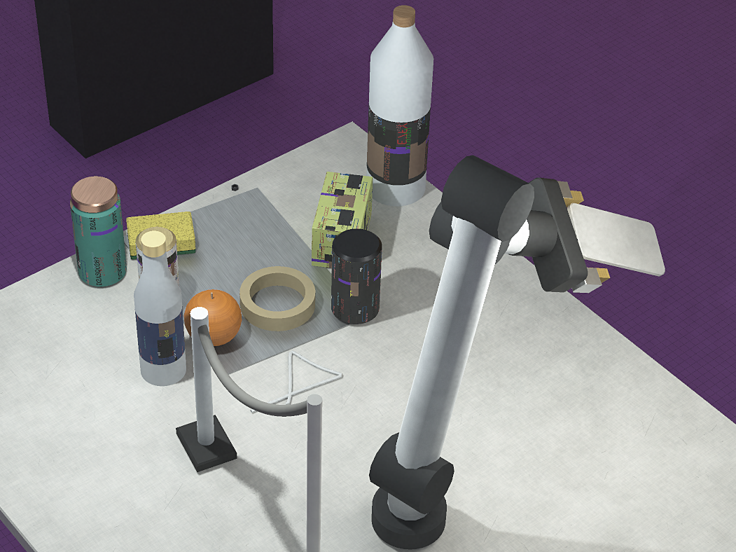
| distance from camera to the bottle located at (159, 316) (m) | 2.18 |
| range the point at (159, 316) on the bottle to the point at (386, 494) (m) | 0.36 |
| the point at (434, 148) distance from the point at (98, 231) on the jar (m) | 1.77 |
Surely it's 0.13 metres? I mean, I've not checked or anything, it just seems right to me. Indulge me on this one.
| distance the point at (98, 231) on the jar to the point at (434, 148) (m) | 1.77 |
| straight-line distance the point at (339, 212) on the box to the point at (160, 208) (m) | 1.47 |
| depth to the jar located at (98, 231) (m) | 2.32 |
